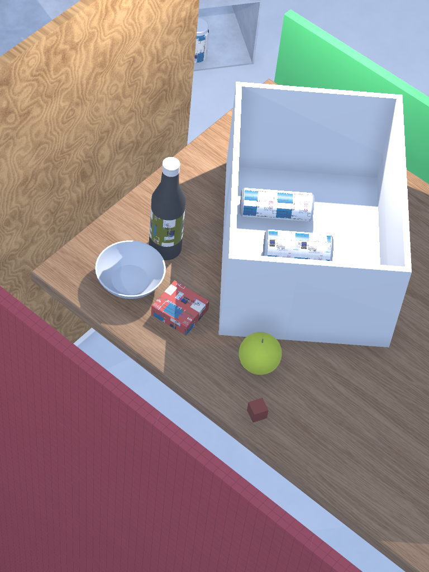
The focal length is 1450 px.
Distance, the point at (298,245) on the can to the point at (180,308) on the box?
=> 0.24 m
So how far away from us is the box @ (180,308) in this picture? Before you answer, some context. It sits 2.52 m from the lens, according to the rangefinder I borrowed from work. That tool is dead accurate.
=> 2.52 m
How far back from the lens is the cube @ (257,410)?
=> 2.41 m
